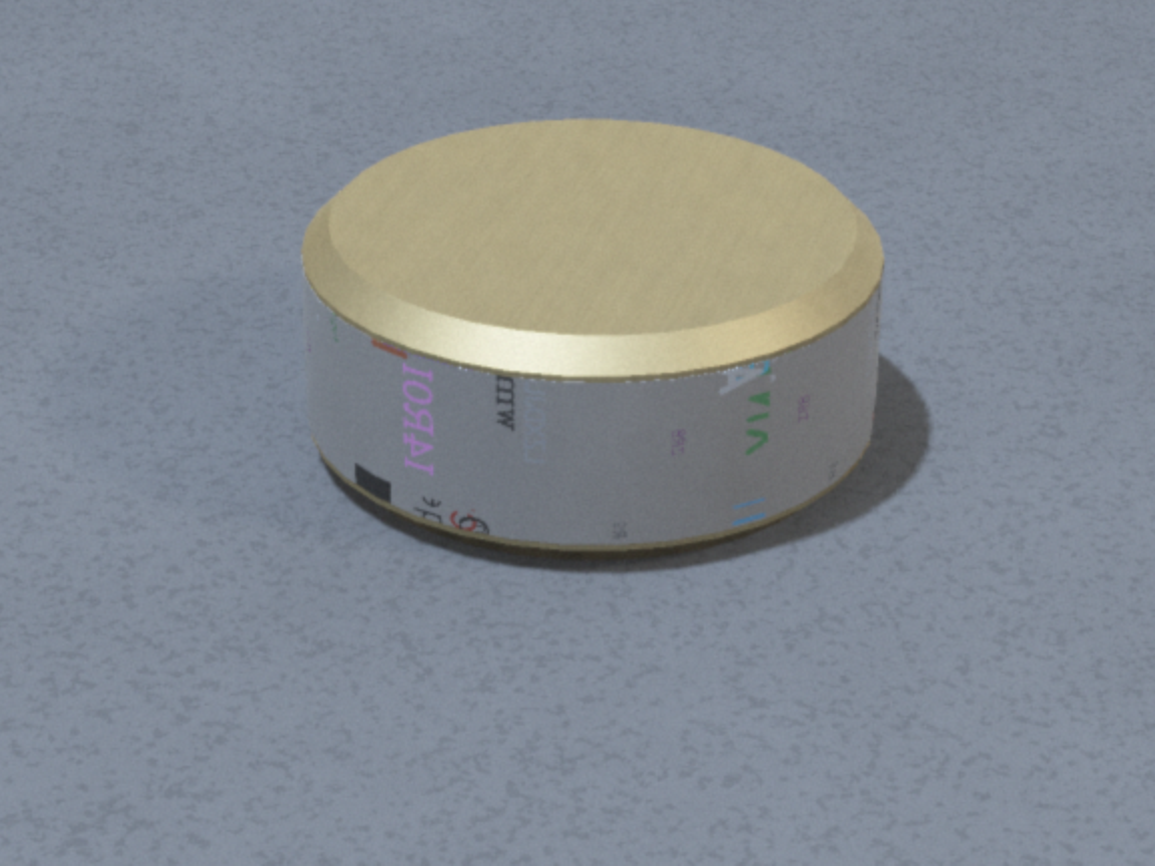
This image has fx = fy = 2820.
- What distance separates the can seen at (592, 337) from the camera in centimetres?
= 37.7
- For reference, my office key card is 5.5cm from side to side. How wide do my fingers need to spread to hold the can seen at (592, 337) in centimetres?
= 8.2
